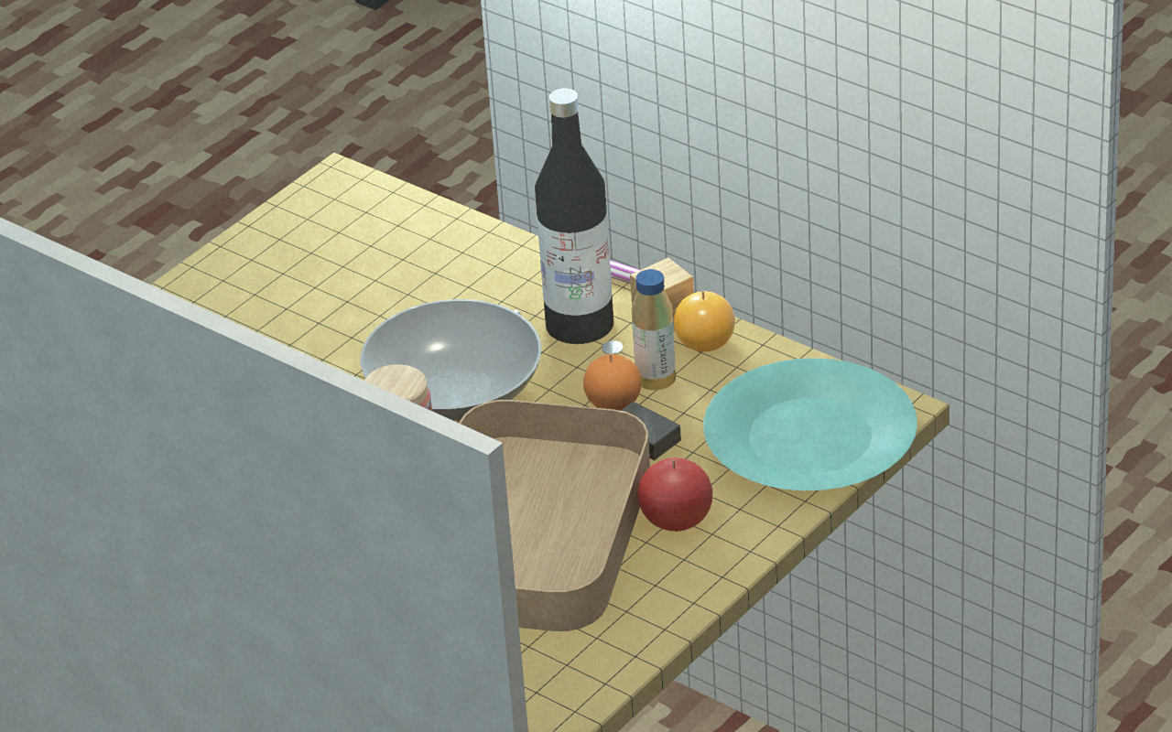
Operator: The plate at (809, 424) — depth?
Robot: 393 cm or so.
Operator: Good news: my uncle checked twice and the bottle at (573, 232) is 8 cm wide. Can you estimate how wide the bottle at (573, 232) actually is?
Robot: 8 cm, going by the figure you gave.
